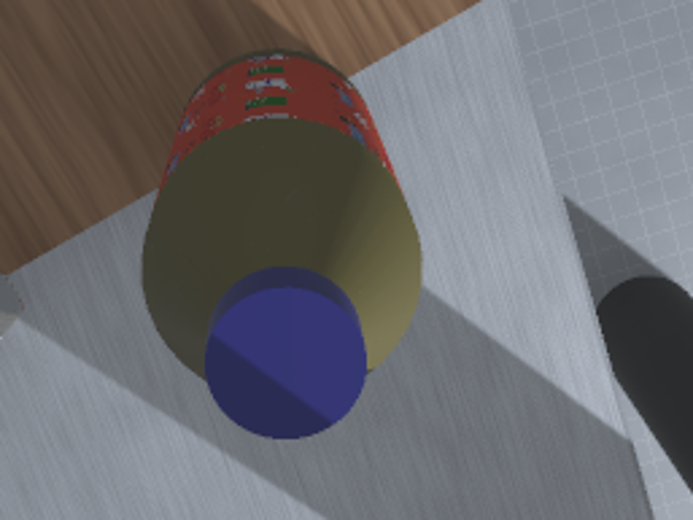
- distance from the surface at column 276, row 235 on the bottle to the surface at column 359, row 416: 19.9 cm
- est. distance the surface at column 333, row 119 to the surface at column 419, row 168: 11.6 cm
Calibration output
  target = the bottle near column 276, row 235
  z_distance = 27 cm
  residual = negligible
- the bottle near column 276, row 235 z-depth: 27 cm
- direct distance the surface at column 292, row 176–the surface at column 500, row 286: 17.8 cm
